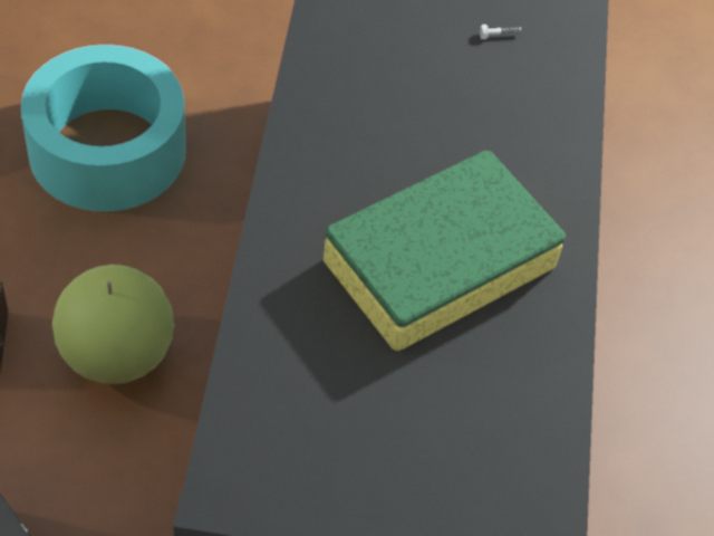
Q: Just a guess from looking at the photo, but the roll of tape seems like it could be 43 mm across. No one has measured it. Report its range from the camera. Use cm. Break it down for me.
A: Actual size ≈ 10.3 cm
Endpoints: (25, 130), (185, 125)
Size in the image = sqrt((185 - 25)^2 + (130 - 125)^2) = 160 px
Focal length ≈ 1440 px
Distance from the camera = focal length * actual size / size in the image = 1440 * 10.3 / 160 = 92.7 cm
